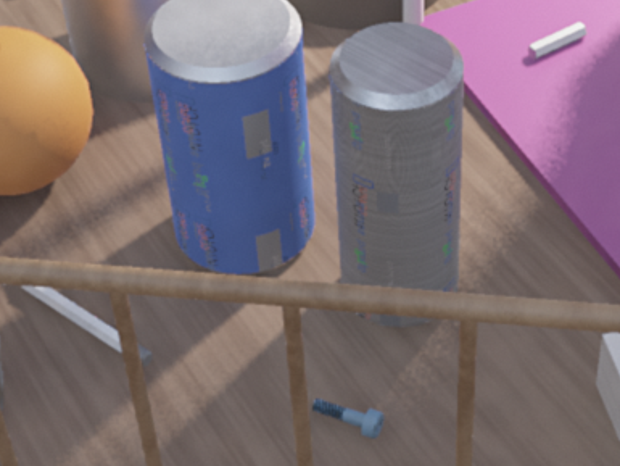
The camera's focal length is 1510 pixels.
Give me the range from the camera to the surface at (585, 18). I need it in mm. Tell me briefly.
809 millimeters from the camera.
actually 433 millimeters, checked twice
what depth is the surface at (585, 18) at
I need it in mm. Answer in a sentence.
The camera is 433 millimeters from the surface at (585, 18).
